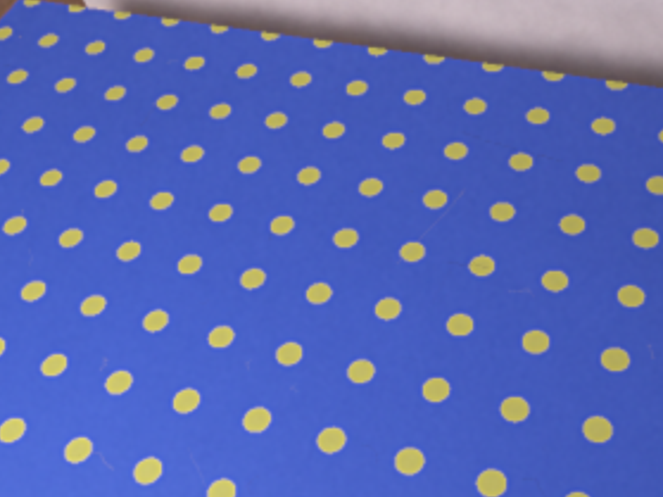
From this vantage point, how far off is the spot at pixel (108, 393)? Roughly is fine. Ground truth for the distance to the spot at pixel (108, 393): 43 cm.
43 cm
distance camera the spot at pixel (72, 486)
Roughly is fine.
40 cm
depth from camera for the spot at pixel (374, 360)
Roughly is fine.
41 cm
